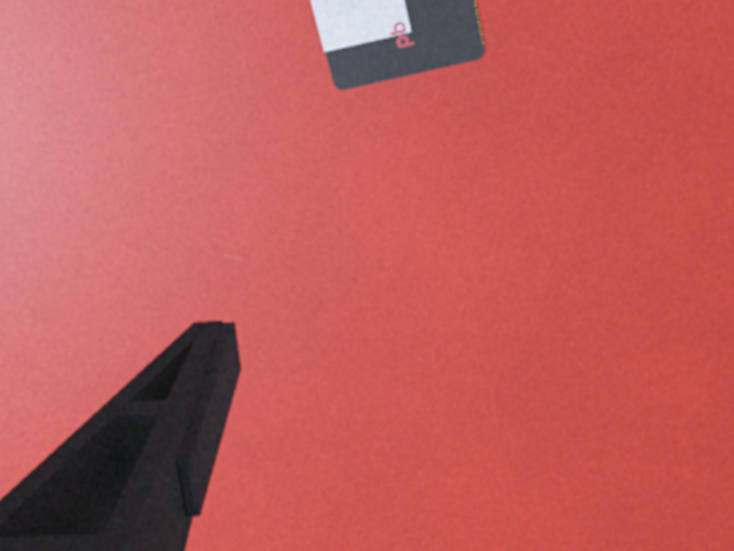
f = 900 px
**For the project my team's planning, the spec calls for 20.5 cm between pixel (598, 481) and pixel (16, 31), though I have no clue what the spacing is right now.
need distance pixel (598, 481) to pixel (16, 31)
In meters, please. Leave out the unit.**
0.296

